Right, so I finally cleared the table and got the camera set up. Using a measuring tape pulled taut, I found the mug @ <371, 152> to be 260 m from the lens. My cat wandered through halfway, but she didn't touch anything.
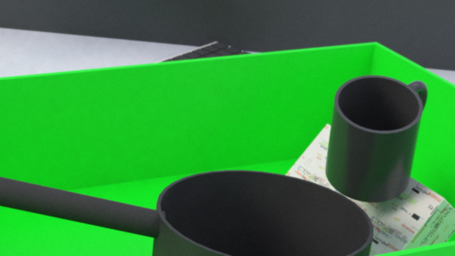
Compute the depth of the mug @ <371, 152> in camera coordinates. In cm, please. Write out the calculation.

260 m can't be right, so I'll go by the picture.
Actual span ≈ 7.1 cm
Edges: (330, 132), (416, 144)
Span in pixels = √((416 − 330)² + (144 − 132)²) = 87 px
Focal length ≈ 1530 px
Depth = focal length × actual span ÷ span in pixels = 1530 × 7.1 ÷ 87 = 124.9 cm
